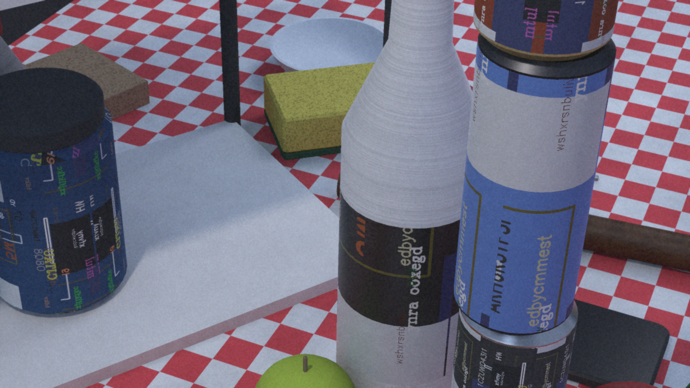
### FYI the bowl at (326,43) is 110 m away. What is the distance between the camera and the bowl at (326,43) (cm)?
110 m can't be right. It looks like about 107.4 cm.

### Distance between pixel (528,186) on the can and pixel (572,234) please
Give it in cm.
3.5 cm.

